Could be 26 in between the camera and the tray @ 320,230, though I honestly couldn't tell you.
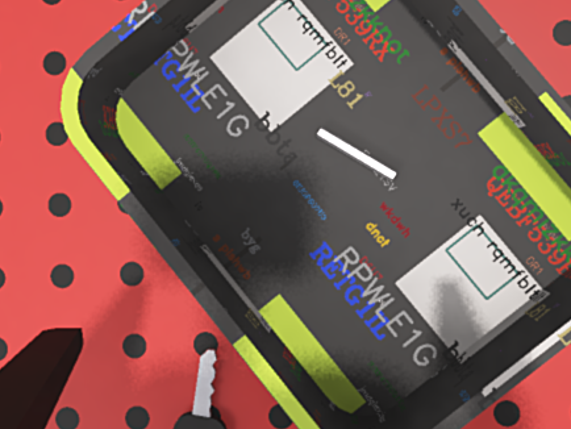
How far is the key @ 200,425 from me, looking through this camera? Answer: about 9.5 in
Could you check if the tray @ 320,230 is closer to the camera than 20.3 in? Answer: yes
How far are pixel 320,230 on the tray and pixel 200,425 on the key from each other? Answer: about 3.4 in
